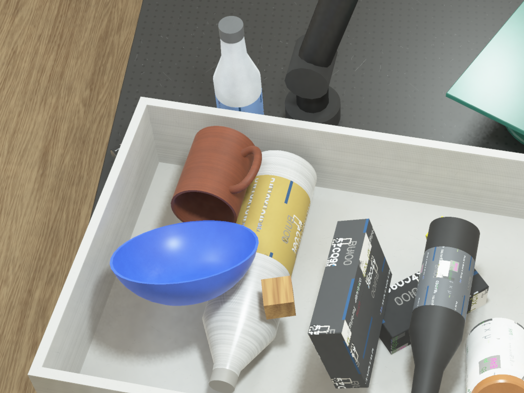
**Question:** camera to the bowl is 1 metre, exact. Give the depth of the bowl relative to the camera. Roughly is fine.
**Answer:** 1 metre

